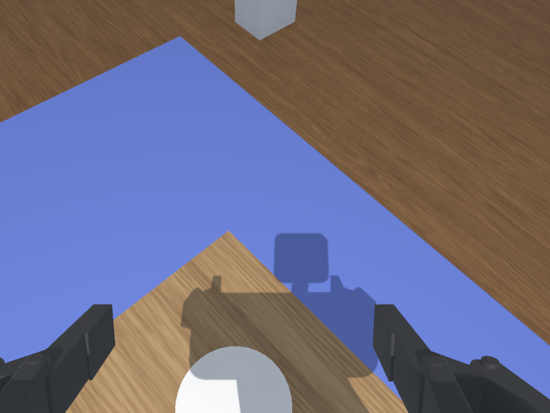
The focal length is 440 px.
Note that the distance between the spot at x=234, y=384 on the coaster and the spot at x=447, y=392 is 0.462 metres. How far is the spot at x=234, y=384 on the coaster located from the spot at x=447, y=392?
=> 0.462 metres
